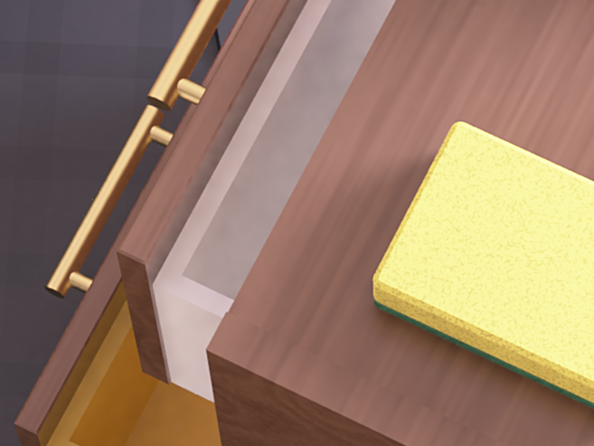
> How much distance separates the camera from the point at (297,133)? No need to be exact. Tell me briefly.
The distance from the camera to the point at (297,133) is 1.6 m.
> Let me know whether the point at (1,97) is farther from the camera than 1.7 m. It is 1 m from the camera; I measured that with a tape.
no
